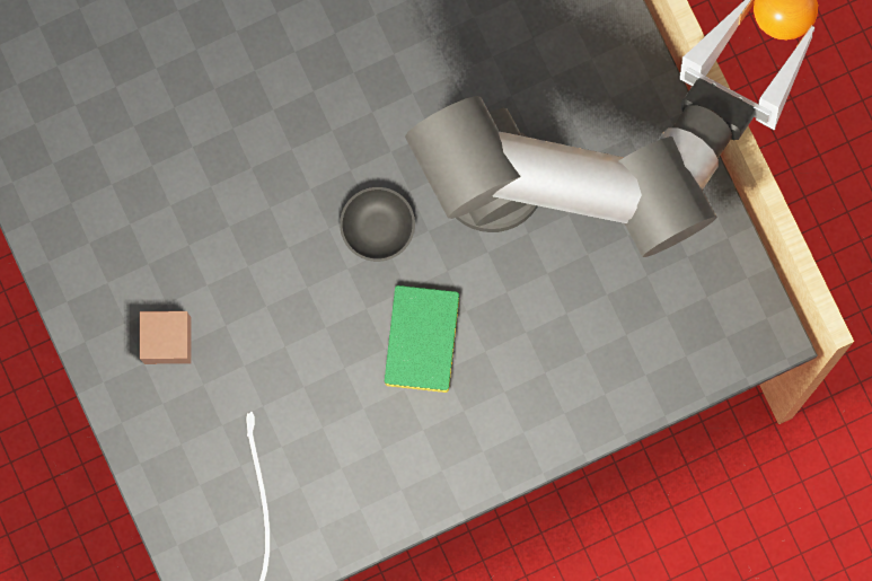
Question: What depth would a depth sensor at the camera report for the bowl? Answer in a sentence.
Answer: It's roughly 4.08 m from the lens.

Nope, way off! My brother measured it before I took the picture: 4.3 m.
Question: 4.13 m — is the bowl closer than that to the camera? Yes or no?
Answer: no

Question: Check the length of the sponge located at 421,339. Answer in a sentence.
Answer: It's 0.12 m long.

